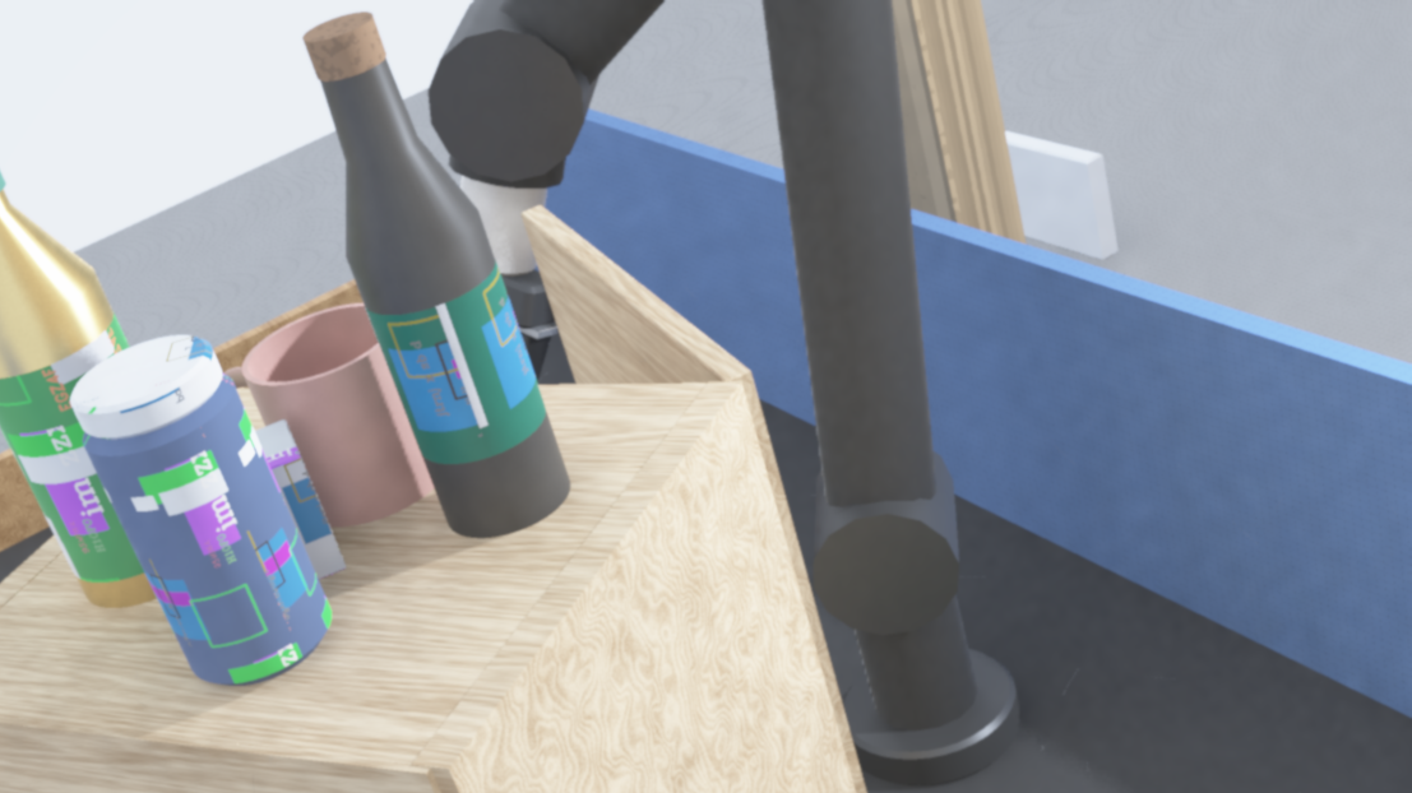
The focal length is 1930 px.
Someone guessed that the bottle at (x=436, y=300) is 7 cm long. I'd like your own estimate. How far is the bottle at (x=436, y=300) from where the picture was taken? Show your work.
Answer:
Actual size ~ 23.5 cm
Opposite edges: (331, 19), (523, 528)
Size in the image = sqrt((523 - 331)**2 + (528 - 19)**2) = 544 px
Depth = focal length * actual size / size in the image = 1930 * 23.5 / 544 = 83.4 cm
